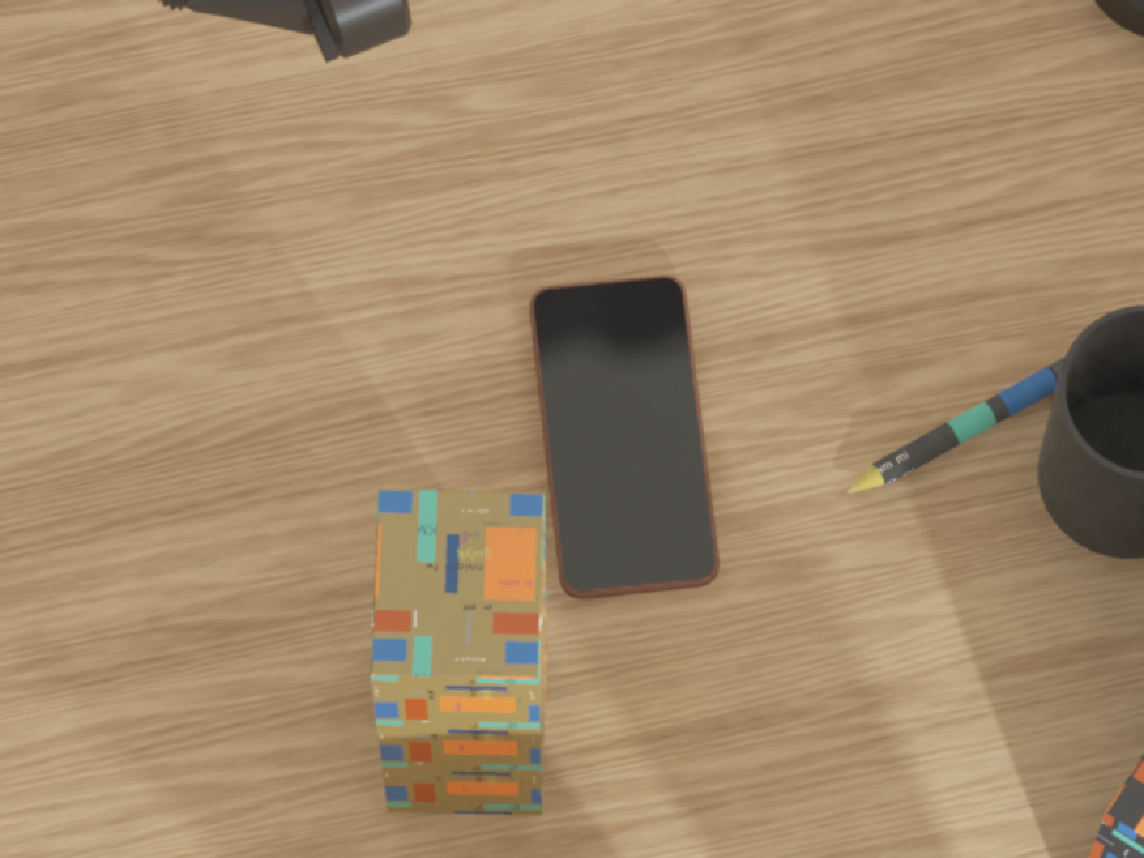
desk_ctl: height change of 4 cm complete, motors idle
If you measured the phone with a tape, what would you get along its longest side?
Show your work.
Depth ≈ 238.6 cm
Opposite edges: (606, 281), (641, 592)
Size in the image = √((641 − 606)² + (592 − 281)²) = 313 px
Focal length ≈ 5200 px
True size = depth × size in the image / focal length = 238.6 × 313 / 5200 = 14.4 cm
